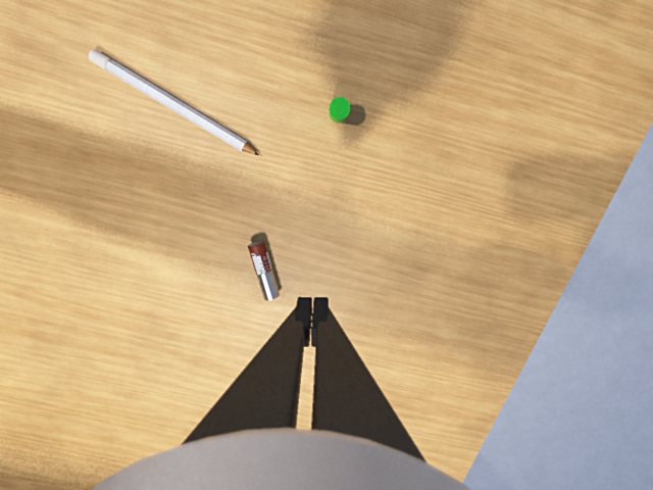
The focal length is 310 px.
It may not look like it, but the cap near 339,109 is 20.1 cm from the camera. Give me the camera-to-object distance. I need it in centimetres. 20.1 cm
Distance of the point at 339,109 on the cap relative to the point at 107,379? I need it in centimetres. ~31.7 cm
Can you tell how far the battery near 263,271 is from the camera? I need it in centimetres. ~24.5 cm
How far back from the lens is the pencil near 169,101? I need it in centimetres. ~21.4 cm
